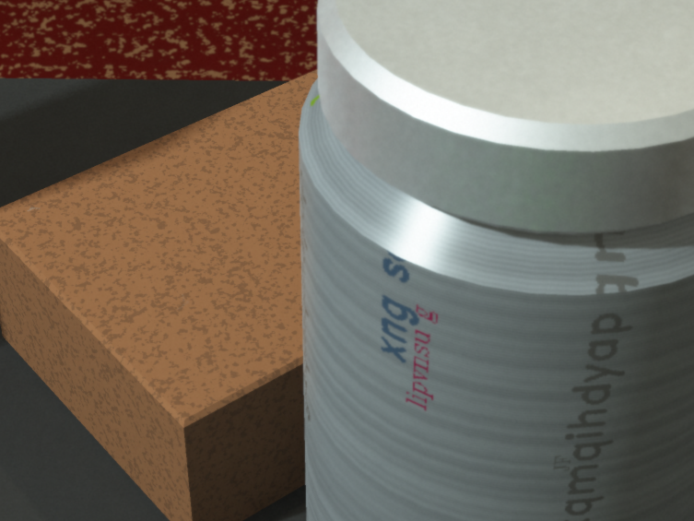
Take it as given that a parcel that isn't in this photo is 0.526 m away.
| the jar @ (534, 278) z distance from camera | 0.178 m. |
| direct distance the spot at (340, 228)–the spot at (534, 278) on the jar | 0.025 m. |
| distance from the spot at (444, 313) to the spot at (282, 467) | 0.101 m. |
